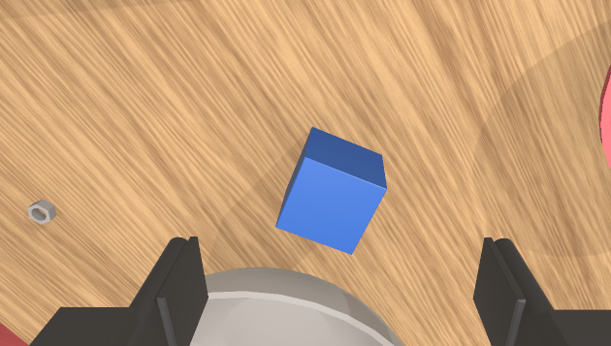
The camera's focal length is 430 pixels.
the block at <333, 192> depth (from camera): 15.7 cm.
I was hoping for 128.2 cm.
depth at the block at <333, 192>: 15.7 cm.
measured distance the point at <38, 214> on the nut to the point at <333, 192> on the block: 14.6 cm.
